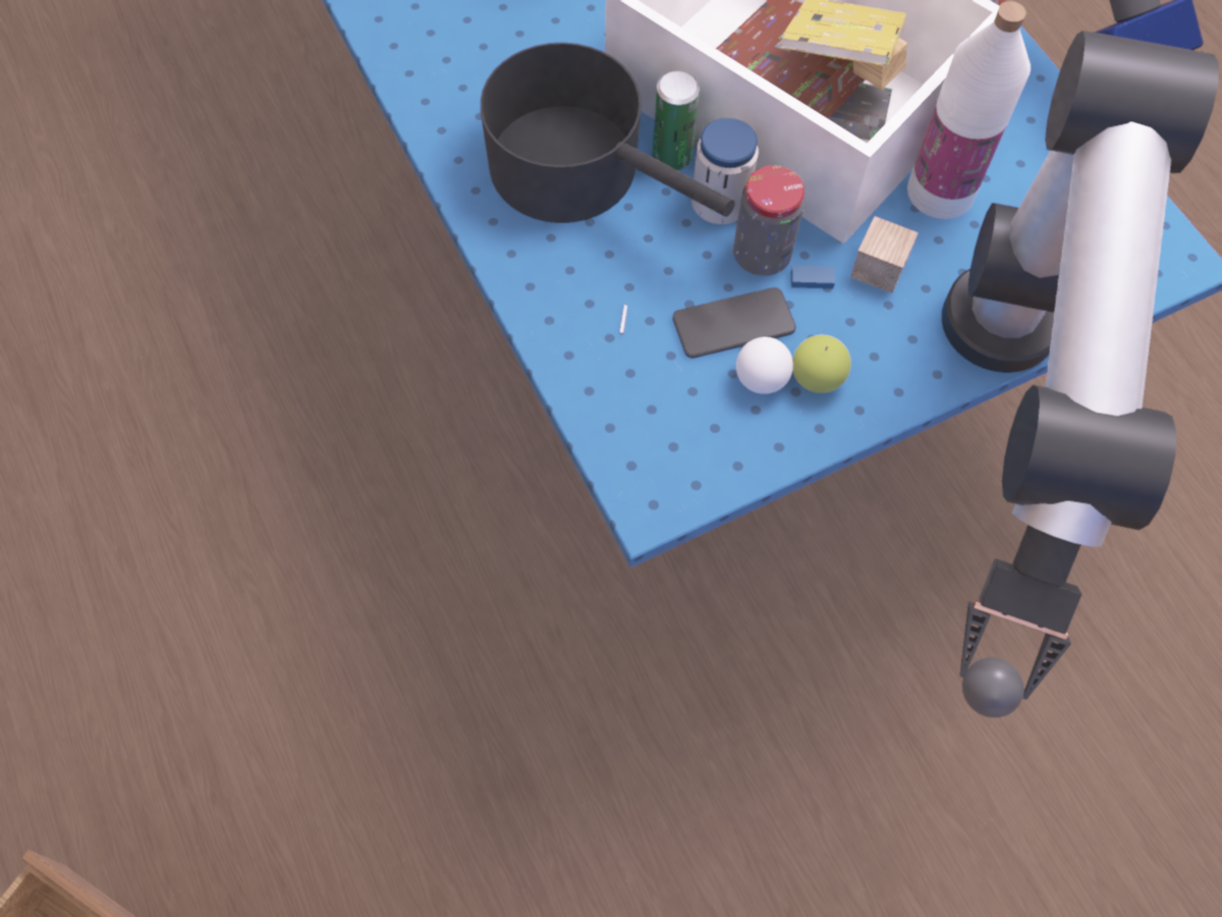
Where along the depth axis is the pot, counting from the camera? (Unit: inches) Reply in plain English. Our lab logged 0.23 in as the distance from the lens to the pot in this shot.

I think there's been a mix-up: it looks like 66.5 in, not 0.23 in.

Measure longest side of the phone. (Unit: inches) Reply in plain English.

Around 5.6 in long.

